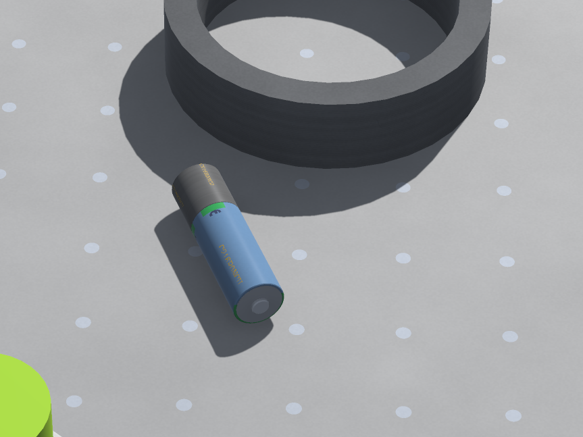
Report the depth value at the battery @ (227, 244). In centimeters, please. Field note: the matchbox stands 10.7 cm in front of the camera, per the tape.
It's roughly 73.1 cm from the lens.

